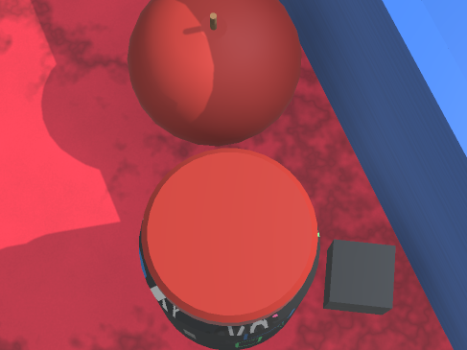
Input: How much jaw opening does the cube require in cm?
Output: 2.7 centimetres
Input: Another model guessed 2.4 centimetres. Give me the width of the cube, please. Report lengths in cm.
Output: 2.7 centimetres
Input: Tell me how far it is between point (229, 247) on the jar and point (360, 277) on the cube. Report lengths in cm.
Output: 8.8 centimetres
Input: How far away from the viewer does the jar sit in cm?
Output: 28.6 centimetres
